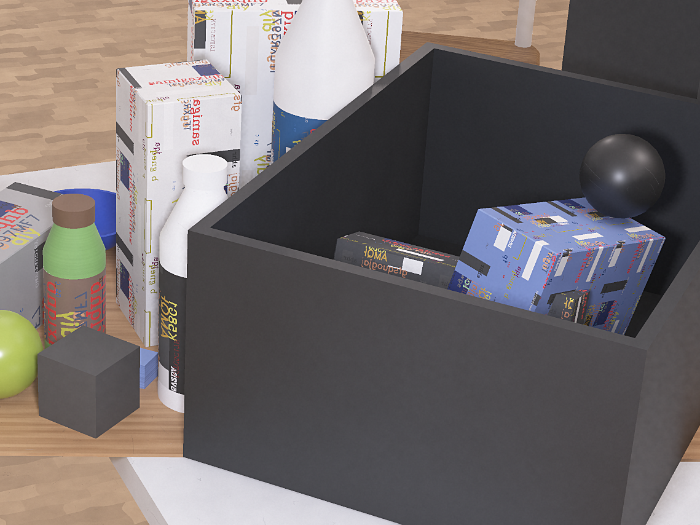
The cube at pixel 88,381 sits 48.4 inches from the camera.
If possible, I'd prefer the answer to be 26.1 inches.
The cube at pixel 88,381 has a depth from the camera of 48.4 inches.
